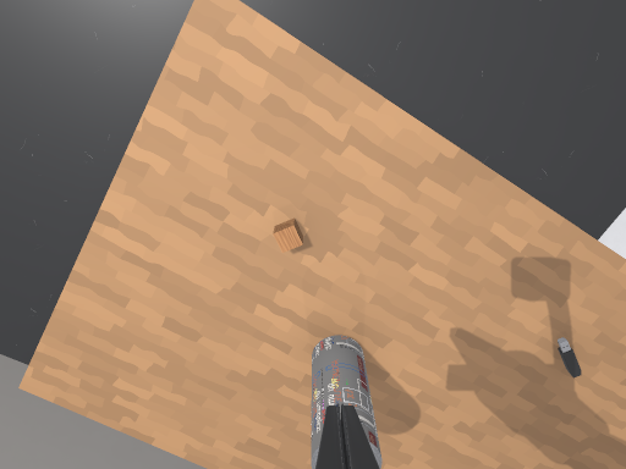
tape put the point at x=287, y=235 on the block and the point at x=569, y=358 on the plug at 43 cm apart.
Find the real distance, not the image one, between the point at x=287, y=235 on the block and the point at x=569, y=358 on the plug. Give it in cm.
43 cm
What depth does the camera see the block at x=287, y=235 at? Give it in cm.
Approximately 50.9 cm
